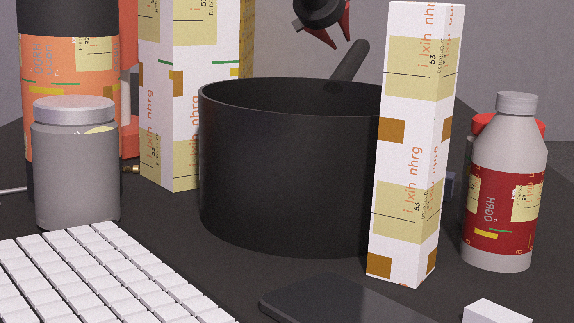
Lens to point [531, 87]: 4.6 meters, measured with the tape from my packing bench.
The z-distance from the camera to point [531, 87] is 4.6 meters.
